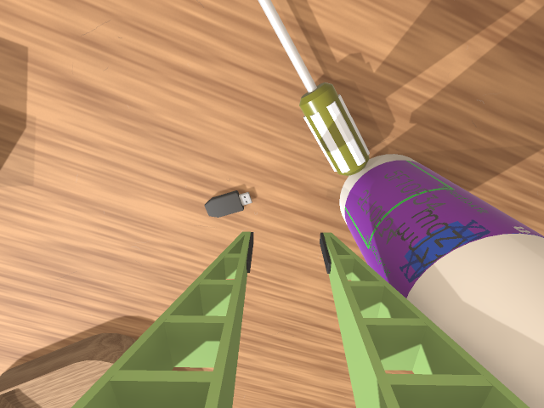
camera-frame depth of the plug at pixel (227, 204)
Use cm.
19.6 centimeters

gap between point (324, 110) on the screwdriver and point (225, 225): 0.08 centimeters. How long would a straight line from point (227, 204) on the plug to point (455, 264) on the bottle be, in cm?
13.7 centimeters

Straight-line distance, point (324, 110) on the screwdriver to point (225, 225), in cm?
Roughly 10.4 centimeters. The 0.08 centimeters figure must have the wrong number or unit.

